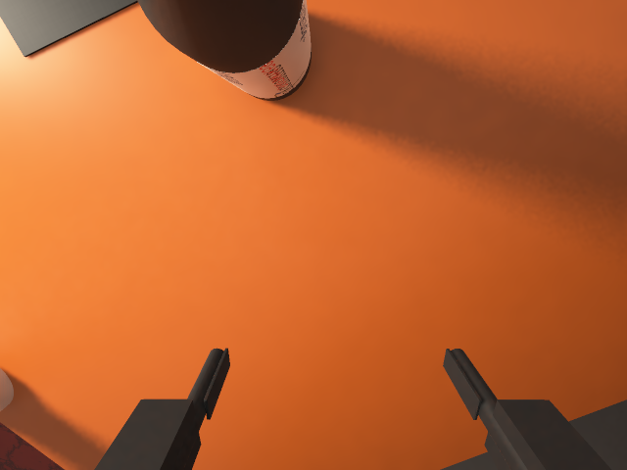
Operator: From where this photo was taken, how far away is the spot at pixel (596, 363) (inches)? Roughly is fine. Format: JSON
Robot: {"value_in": 11}
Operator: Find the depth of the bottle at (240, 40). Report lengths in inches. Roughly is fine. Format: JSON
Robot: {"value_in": 4}
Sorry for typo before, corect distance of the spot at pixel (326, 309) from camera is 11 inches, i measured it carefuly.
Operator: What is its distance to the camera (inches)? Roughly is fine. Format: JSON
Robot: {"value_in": 11}
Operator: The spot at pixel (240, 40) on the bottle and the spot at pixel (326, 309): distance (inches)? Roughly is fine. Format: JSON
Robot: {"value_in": 9}
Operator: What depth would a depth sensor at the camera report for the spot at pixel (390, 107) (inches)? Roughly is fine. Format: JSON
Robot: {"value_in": 9}
